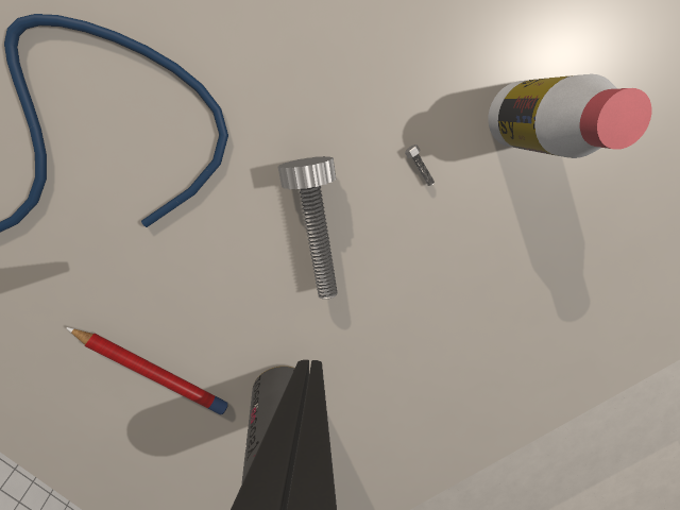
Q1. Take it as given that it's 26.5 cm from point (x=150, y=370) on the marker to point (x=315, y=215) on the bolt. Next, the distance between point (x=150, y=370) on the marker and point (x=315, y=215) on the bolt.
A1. 26.5 cm

